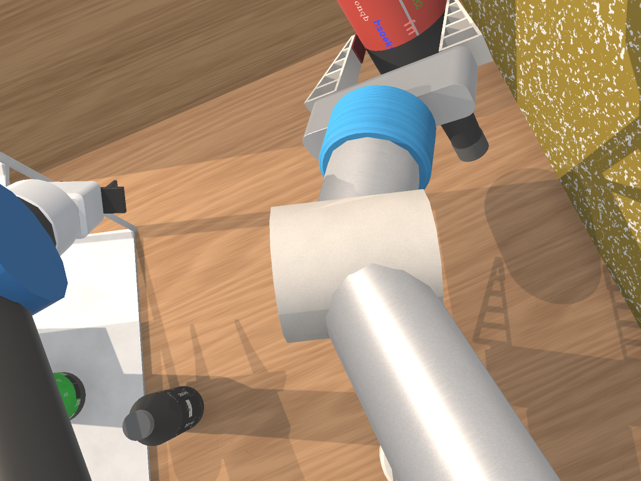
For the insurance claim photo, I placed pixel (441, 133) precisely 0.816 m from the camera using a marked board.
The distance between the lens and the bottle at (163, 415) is 0.628 m.
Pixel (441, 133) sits 0.816 m from the camera.
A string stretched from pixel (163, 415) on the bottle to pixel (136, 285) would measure 0.227 m.
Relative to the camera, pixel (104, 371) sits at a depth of 0.772 m.
